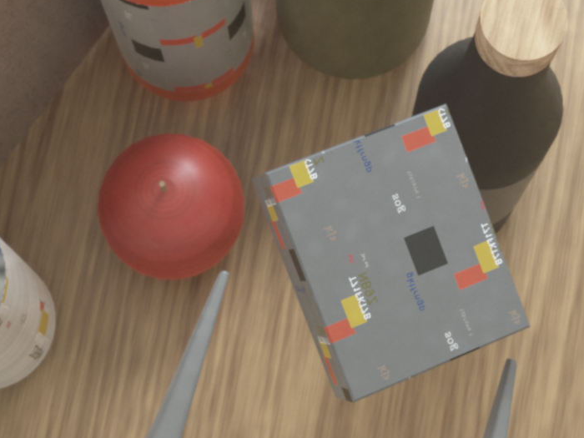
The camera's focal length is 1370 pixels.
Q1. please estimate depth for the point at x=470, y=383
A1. 67 centimeters

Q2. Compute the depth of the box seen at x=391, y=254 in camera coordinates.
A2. 46.2 centimeters

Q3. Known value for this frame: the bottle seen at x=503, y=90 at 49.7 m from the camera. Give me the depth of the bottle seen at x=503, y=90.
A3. That 49.7 m doesn't fit this picture. I'd estimate 49.7 centimeters.

